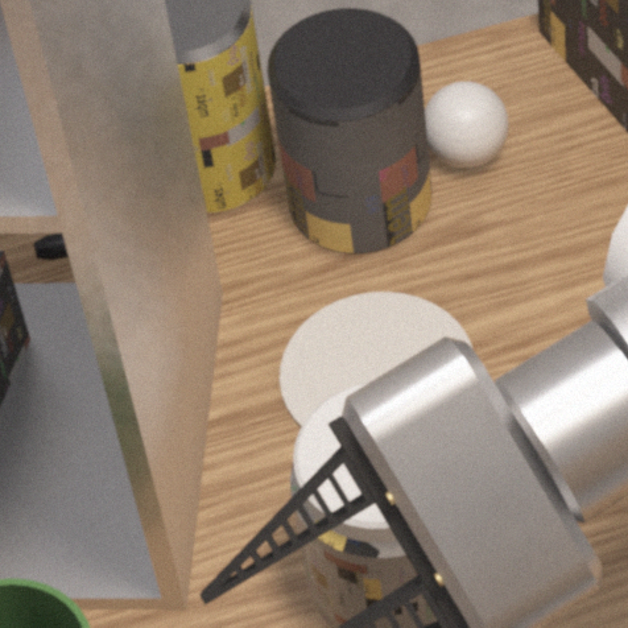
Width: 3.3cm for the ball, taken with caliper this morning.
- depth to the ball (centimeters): 102.5
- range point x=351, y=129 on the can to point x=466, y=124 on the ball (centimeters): 7.7
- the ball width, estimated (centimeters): 3.3
